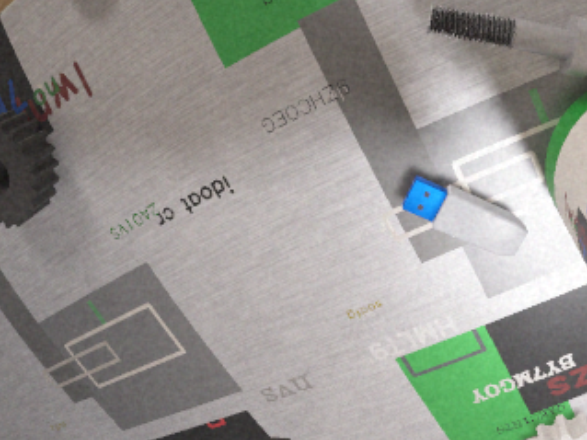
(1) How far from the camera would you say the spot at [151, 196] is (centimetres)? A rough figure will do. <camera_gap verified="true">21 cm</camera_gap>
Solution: 21 cm
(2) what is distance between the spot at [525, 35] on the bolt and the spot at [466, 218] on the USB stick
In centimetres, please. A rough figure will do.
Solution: 6 cm
